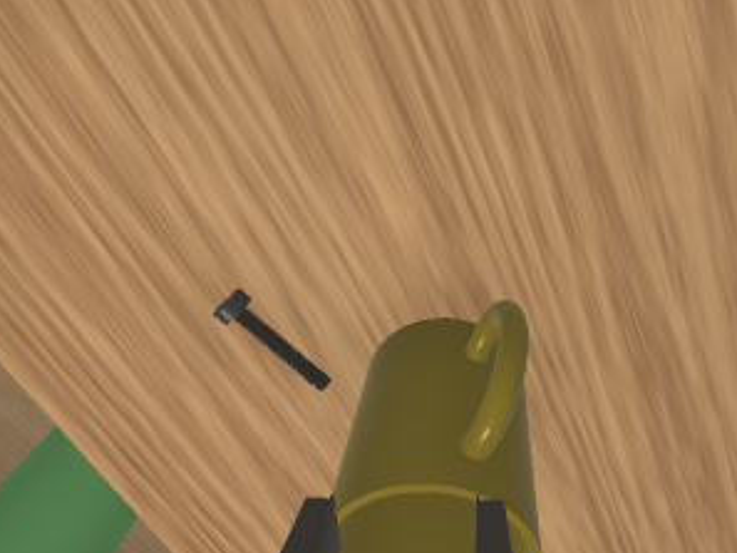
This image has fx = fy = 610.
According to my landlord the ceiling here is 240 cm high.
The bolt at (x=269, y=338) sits 26.6 cm from the camera.
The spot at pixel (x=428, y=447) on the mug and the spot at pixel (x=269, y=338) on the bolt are 10.2 cm apart.
